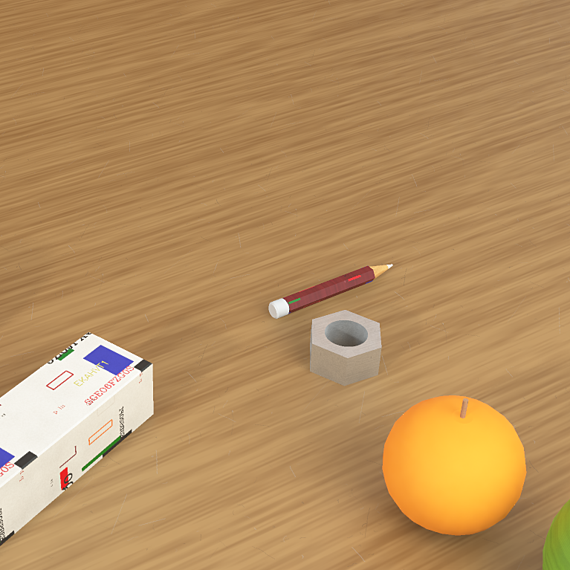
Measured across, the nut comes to 4 centimeters.
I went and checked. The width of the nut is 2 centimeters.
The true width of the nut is 2 centimeters.
